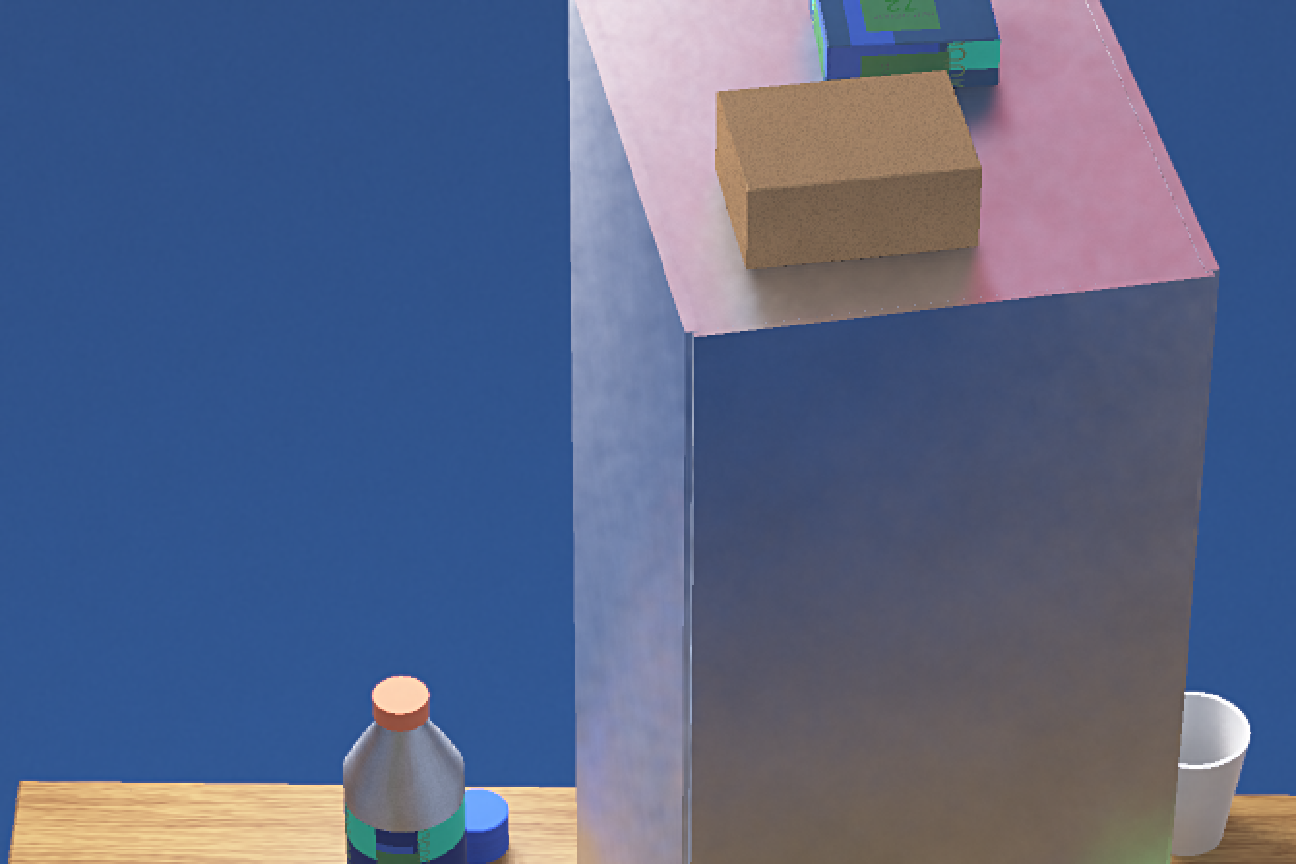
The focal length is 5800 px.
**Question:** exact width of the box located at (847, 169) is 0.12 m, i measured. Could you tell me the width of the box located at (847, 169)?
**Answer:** 0.12 m

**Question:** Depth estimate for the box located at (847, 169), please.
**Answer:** 2.63 m

